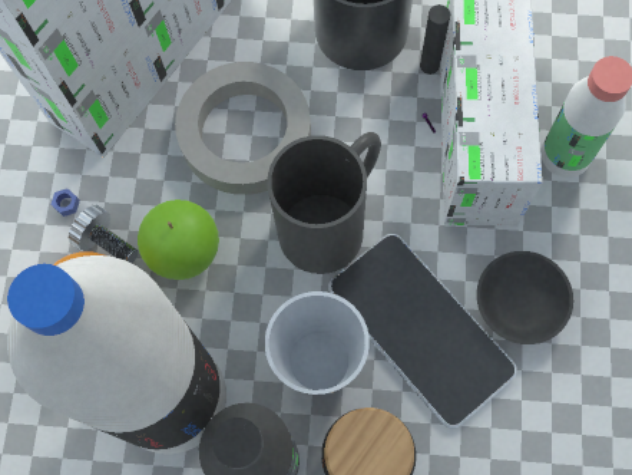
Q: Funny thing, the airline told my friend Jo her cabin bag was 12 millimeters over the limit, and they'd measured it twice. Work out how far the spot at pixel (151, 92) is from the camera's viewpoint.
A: 763 millimeters
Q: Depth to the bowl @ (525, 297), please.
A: 699 millimeters
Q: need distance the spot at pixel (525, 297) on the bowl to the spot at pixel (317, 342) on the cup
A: 173 millimeters
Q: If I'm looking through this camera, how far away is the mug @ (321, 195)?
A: 733 millimeters
